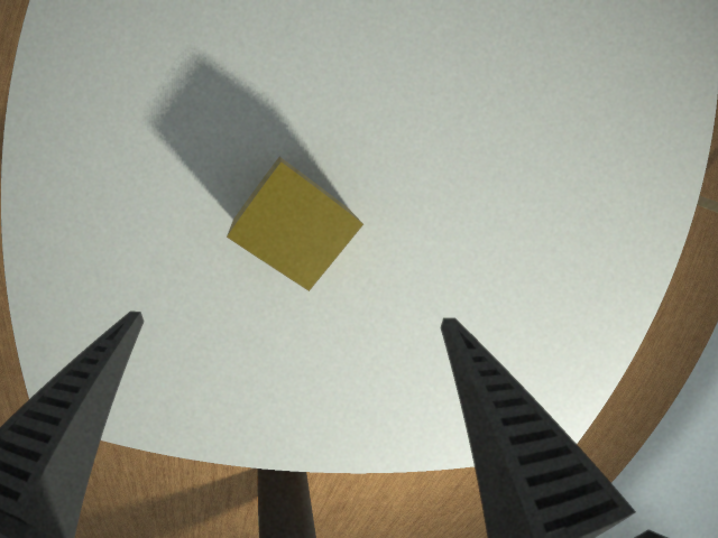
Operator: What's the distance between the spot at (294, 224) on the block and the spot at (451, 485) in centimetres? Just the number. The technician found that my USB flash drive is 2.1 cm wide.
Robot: 246.6
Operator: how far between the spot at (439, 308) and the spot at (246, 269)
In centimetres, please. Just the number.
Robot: 14
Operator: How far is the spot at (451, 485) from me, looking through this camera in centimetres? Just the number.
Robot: 205.6
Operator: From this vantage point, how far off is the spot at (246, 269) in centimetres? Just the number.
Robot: 21.7
